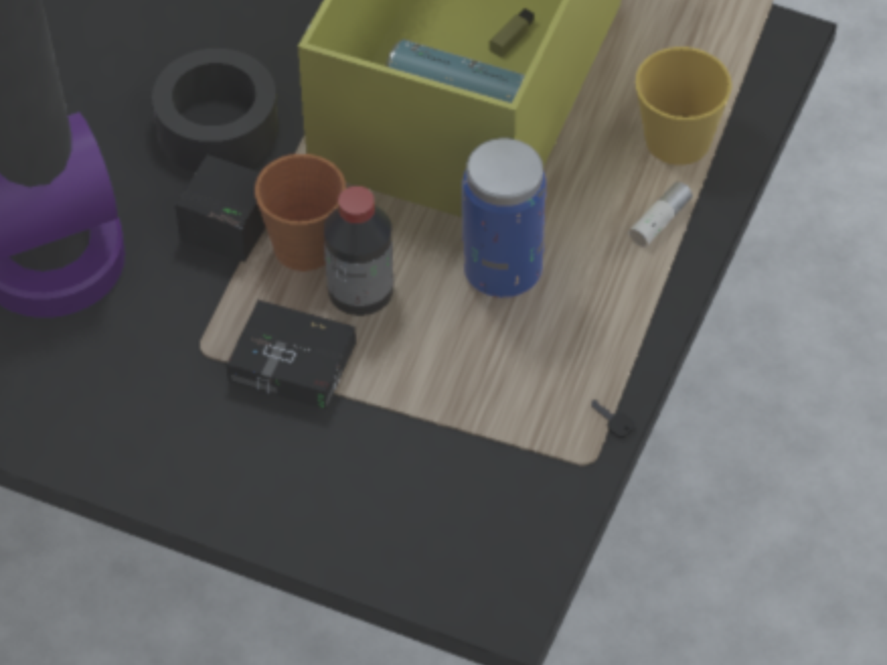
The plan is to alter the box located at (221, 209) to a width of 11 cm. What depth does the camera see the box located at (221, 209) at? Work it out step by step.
True size ~ 7.4 cm
Edges: (183, 194), (263, 221)
Apparent size = sqrt((263 - 183)**2 + (221 - 194)**2) = 84 px
Focal length ~ 2800 px
Depth = focal length * true size / apparent size = 2800 * 7.4 / 84 = 246.7 cm
